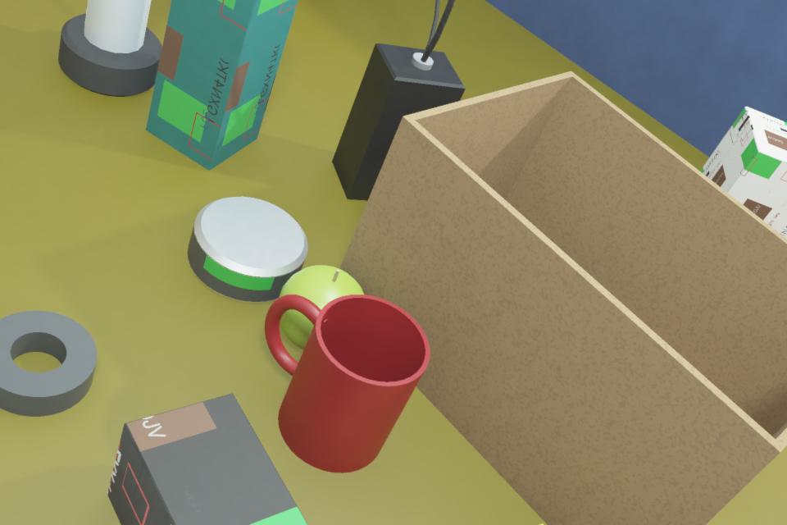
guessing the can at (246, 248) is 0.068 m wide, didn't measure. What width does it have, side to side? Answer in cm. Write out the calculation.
Depth ≈ 66.3 cm
Endpoints: (192, 231), (301, 267)
Apparent span = √((301 − 192)² + (267 − 231)²) = 115 px
Focal length ≈ 920 px
Actual span = depth × apparent span ÷ focal length = 66.3 × 115 ÷ 920 = 8.3 cm
